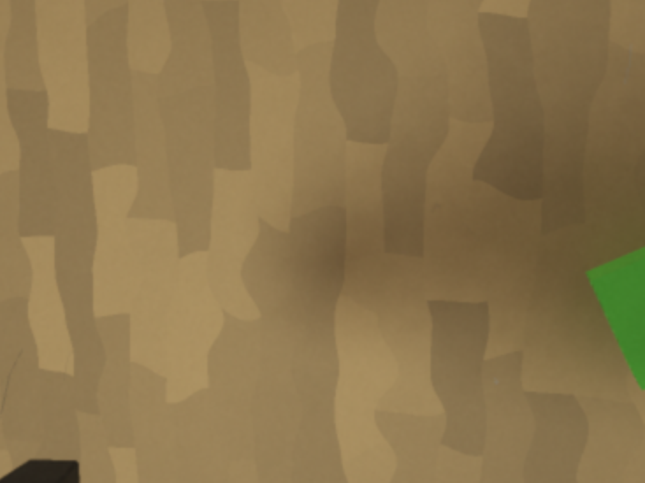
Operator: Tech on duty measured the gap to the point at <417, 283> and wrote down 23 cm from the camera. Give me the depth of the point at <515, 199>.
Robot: The camera is 22 cm from the point at <515, 199>.
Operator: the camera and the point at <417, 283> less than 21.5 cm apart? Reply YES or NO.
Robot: NO.
